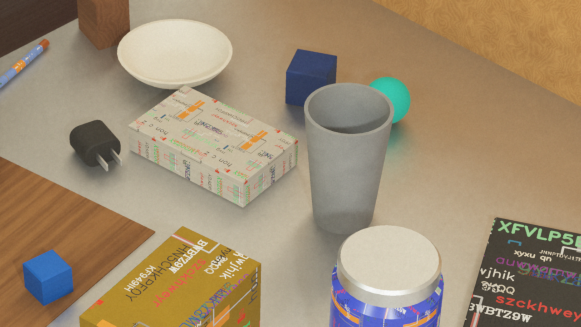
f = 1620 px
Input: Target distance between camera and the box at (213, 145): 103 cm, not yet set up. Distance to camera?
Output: Around 129.8 cm.
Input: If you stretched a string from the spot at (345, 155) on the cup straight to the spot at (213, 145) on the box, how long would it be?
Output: Around 14.3 cm.
